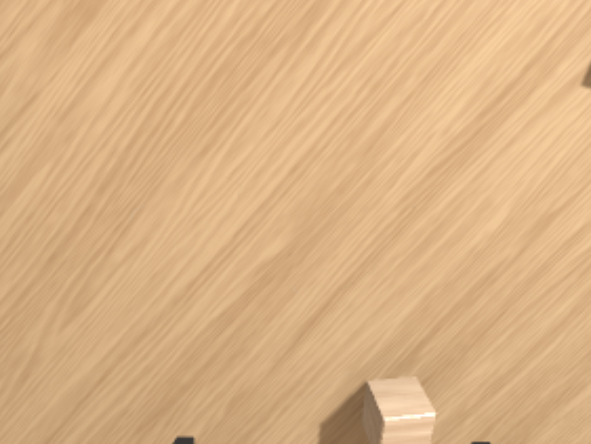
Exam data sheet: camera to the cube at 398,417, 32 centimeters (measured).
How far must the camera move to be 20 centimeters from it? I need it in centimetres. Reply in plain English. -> Going by the figure you gave, it's 12 centimeters.
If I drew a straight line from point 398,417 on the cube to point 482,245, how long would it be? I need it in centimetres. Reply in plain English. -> The vector from point 398,417 on the cube to point 482,245 has a length of 10.9 centimeters.
